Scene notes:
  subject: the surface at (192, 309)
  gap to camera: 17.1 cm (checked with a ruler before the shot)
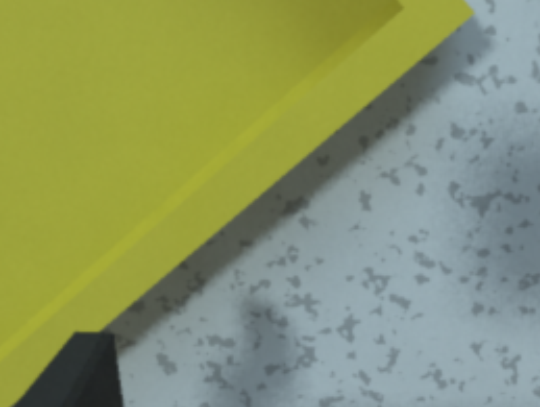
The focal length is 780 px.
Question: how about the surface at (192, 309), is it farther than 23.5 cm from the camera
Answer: No

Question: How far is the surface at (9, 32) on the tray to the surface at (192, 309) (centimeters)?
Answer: 6.6 cm

